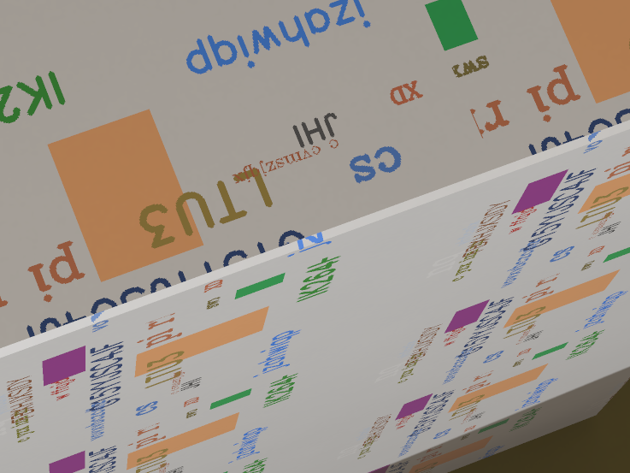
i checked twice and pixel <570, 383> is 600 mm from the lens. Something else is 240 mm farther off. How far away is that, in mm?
840
